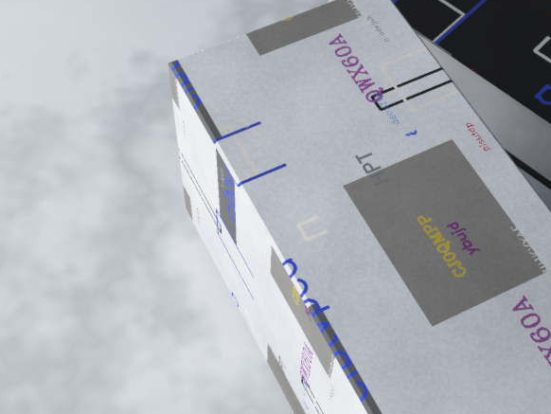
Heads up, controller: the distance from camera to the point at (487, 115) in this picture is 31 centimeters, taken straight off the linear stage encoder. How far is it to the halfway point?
That comes to 15.5 centimeters.

